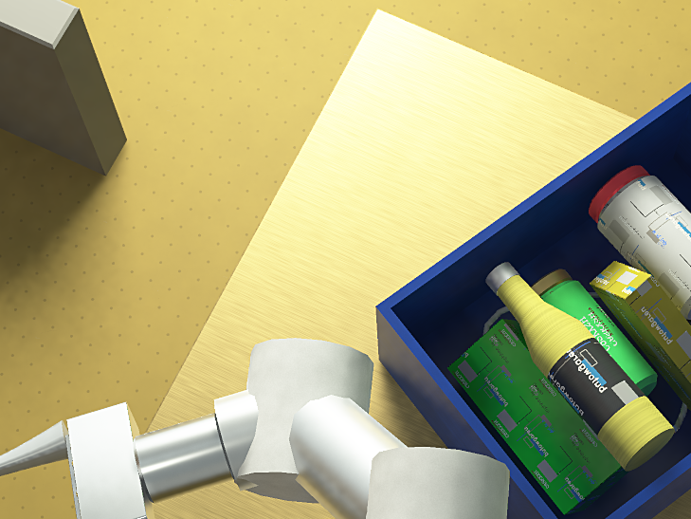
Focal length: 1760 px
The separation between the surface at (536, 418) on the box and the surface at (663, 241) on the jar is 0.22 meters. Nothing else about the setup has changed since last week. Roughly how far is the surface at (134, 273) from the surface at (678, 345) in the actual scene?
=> 1.11 meters
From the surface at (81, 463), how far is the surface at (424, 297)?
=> 0.39 meters
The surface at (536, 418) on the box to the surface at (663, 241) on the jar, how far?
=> 0.22 meters
